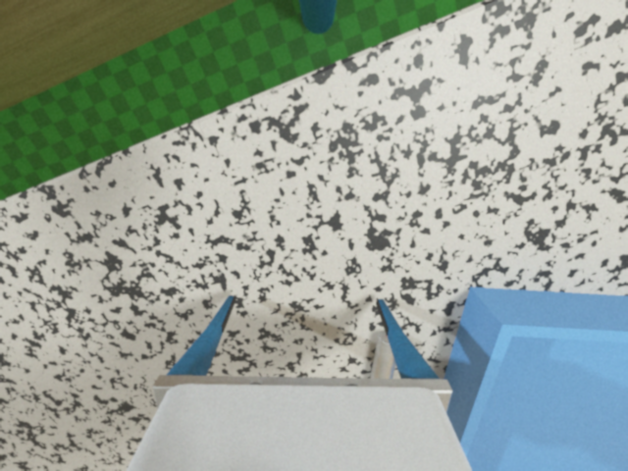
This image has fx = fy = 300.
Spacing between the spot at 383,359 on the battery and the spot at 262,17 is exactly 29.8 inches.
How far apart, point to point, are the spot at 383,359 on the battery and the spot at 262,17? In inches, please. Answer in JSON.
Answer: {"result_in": 29.8}
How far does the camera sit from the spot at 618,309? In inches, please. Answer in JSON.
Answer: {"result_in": 5.1}
